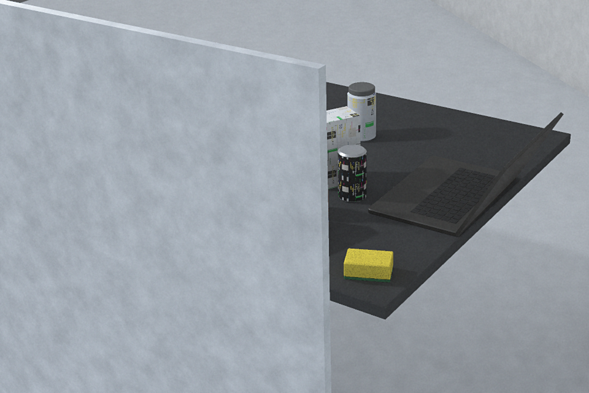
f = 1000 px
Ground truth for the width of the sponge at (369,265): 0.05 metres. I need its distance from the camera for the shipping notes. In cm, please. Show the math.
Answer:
Real span = 5.0 cm (given)
Edge pixels: (367, 280), (369, 250)
Apparent span = √((369 − 367)² + (280 − 250)²) = 30 px
Depth = focal length × real span / apparent span = 1000 × 5.0 / 30 = 166.7 cm
